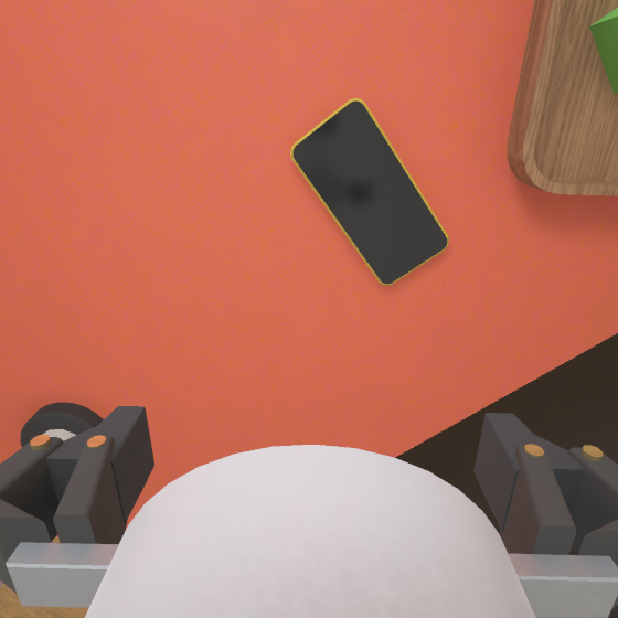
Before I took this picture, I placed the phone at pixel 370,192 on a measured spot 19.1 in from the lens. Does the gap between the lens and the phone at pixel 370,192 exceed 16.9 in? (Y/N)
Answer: Y
